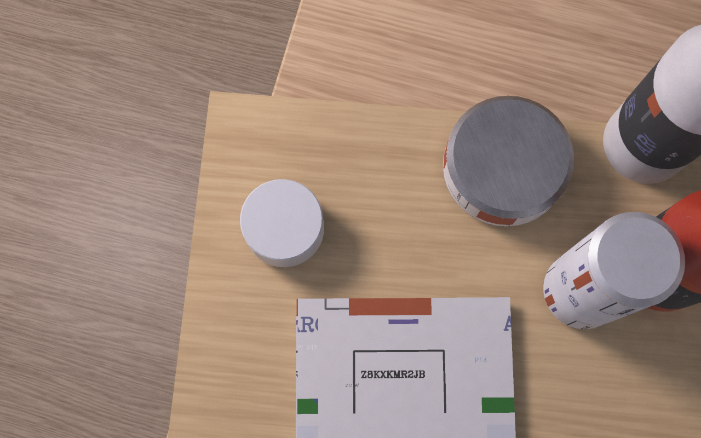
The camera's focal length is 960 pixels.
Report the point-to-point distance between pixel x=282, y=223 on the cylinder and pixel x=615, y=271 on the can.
22 centimetres
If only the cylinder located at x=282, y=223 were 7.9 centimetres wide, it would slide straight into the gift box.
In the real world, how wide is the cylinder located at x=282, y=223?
5.4 centimetres
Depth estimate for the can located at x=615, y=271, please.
51.8 centimetres
